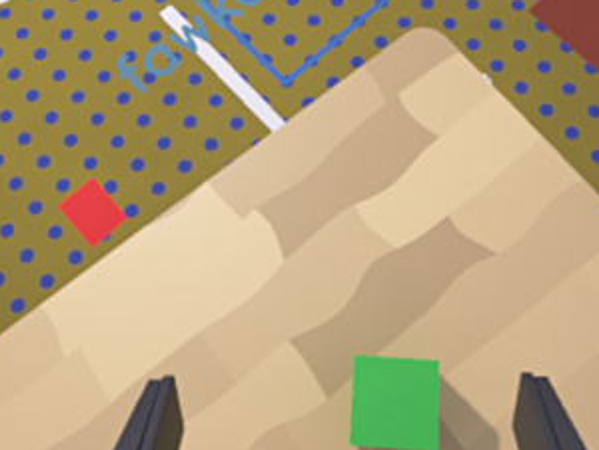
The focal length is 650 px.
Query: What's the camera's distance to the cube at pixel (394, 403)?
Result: Roughly 23.6 centimeters.
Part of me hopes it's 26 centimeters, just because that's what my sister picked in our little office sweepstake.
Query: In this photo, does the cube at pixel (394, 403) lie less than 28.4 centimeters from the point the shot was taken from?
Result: yes
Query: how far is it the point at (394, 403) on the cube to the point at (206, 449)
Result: I'd say 8.2 centimeters.
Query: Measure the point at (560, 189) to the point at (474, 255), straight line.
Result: Straight line: 4.9 centimeters.
